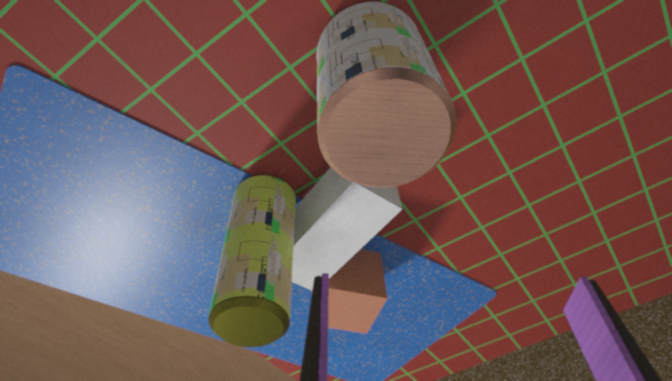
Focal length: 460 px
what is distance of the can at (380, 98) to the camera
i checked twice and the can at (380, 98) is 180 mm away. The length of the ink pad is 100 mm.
180 mm.
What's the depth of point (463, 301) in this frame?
399 mm.
